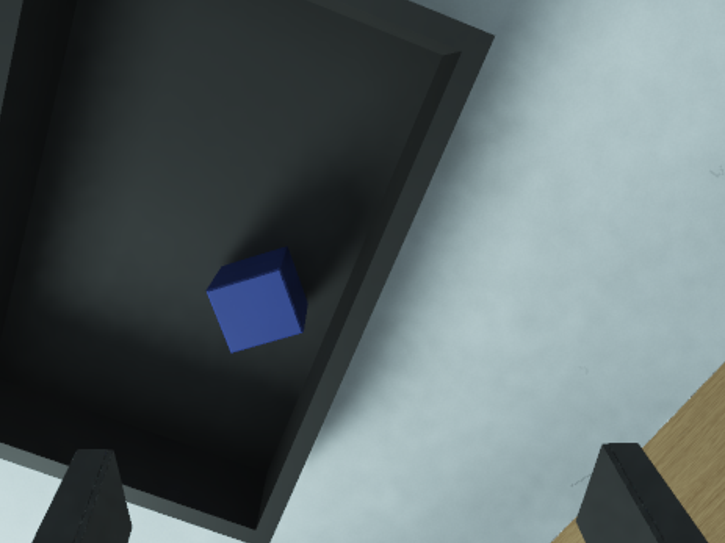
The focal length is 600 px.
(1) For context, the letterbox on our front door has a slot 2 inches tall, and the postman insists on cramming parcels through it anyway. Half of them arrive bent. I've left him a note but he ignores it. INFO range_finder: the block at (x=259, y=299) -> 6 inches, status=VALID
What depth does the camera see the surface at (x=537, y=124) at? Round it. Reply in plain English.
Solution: That's 6 inches.
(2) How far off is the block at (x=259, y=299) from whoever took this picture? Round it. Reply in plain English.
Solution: It's 6 inches away.
